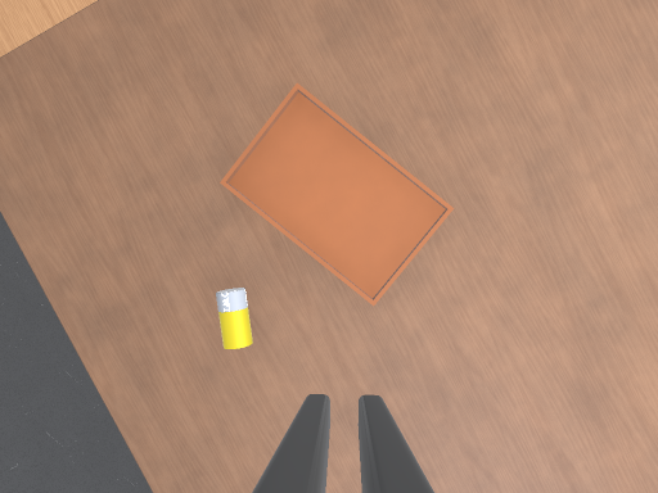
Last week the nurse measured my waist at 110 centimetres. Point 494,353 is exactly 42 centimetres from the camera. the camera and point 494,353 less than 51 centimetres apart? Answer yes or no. yes
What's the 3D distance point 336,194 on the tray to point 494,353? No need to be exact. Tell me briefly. 20 centimetres
